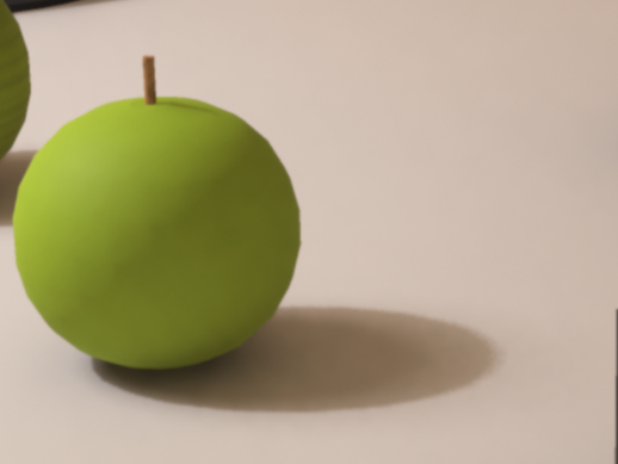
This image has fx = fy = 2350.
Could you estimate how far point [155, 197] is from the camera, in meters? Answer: The depth is 0.473 m.
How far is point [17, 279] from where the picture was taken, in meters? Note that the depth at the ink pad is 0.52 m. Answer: Roughly 0.563 m from the viewpoint.
